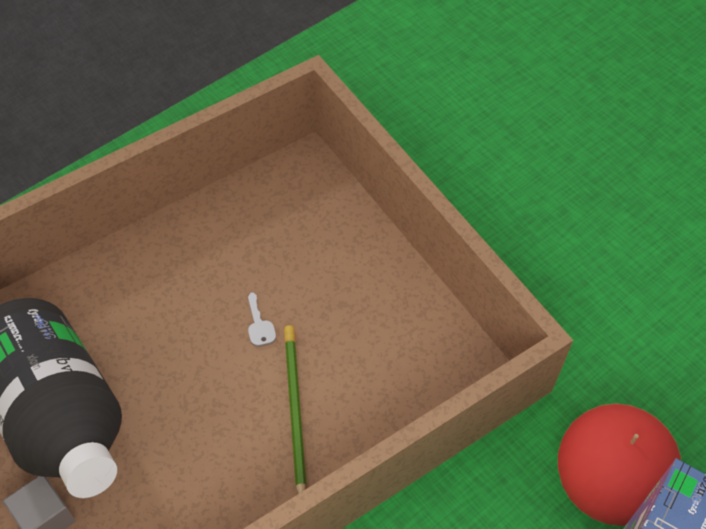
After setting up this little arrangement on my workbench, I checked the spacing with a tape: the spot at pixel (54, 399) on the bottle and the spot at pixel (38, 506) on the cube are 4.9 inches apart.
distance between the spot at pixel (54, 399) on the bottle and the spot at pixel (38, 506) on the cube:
4.9 inches.
